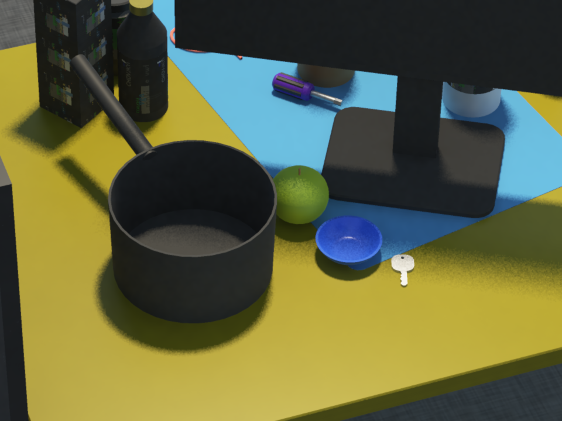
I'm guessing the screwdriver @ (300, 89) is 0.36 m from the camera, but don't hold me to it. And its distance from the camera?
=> 3.43 m
